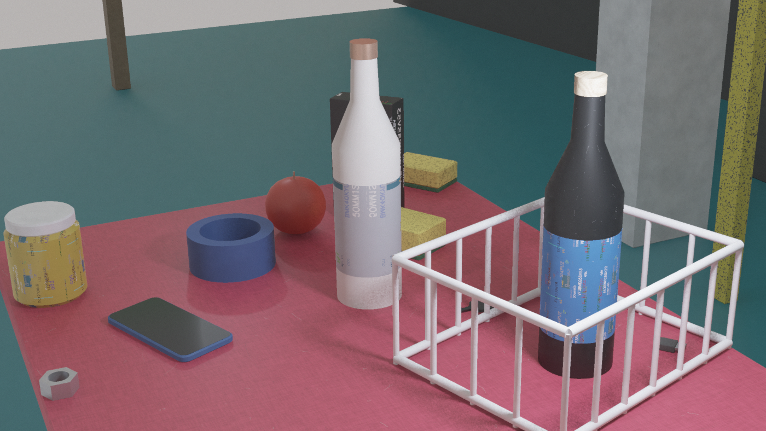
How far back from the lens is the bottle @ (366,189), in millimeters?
1158 millimeters
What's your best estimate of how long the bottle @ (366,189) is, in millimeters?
306 millimeters
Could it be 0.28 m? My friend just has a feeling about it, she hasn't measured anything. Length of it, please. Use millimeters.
306 millimeters
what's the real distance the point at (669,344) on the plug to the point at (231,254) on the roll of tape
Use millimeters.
516 millimeters
